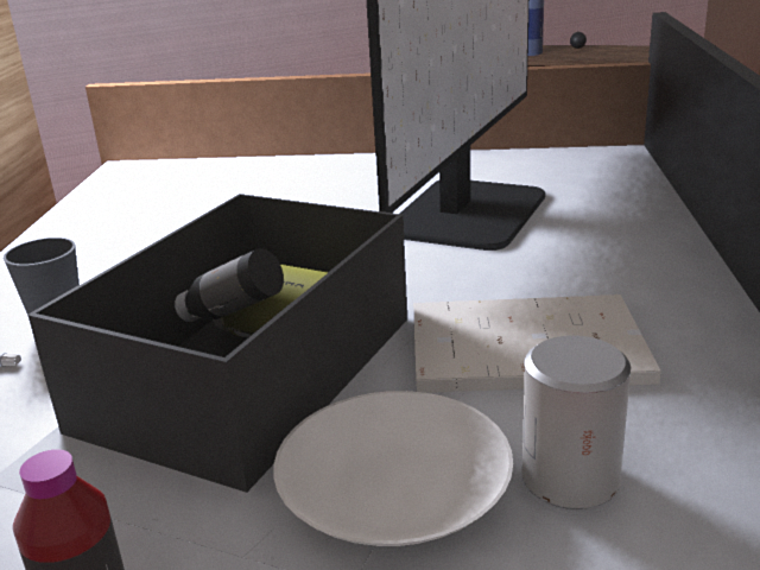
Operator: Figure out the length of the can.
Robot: approx. 12.6 cm
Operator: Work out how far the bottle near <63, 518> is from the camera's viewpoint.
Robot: approx. 49.1 cm
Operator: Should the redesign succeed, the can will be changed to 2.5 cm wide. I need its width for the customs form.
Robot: approx. 7.1 cm
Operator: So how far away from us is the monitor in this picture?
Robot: approx. 99.3 cm
